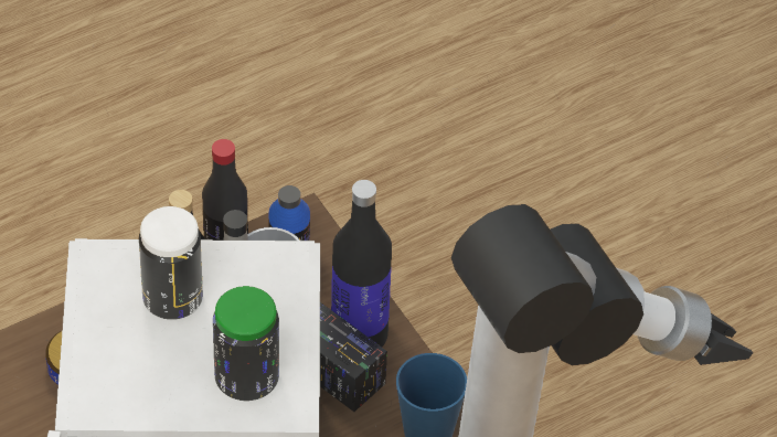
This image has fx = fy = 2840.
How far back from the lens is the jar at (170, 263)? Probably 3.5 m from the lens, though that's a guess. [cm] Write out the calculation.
Physical span ≈ 7.1 cm
Edge pixels: (141, 264), (201, 261)
Span in pixels = √((201 − 141)² + (264 − 261)²) = 60 px
Depth = focal length × physical span / span in pixels = 2840 × 7.1 / 60 = 336.1 cm
